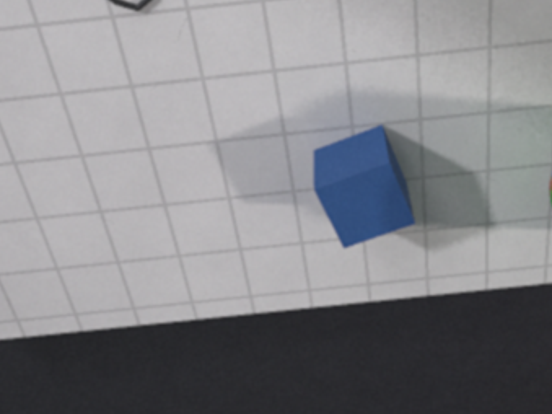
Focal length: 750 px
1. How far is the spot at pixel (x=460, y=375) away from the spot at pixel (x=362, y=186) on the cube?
51.4 in
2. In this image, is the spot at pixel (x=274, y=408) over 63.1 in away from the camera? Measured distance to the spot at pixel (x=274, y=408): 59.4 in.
nope
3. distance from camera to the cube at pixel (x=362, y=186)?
13.1 in
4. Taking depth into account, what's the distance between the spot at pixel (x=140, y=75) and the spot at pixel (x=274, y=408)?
49.3 in
